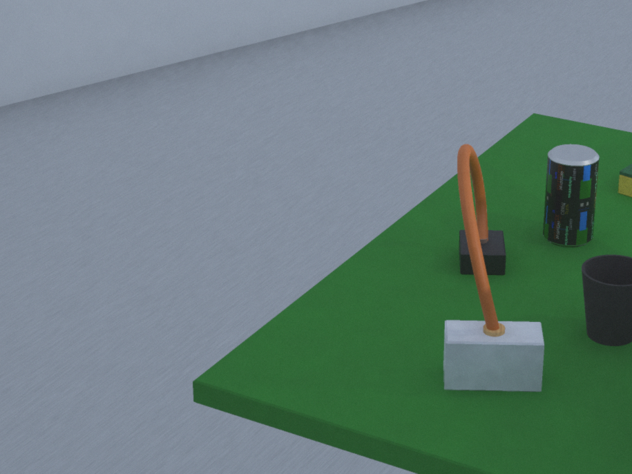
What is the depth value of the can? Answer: 1.92 meters
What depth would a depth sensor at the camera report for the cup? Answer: 1.68 meters
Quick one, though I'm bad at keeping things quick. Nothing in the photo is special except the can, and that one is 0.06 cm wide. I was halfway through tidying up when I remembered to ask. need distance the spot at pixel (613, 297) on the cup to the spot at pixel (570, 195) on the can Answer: 0.26 meters
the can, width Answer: It looks closer to 0.06 meters, so I'd double-check that 0.06 cm.
